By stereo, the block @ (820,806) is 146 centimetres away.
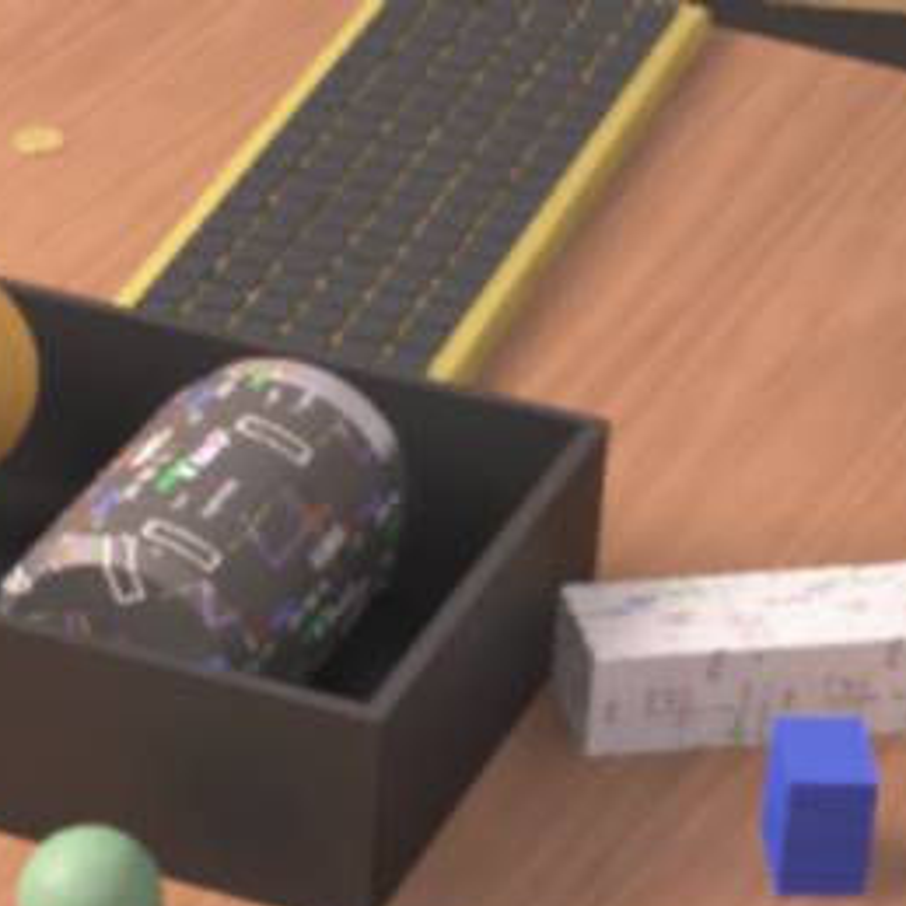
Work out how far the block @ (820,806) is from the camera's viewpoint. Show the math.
Distance ≈ 146.0 cm (your figure)
No estimate is needed, so the answer is 146.0 cm.
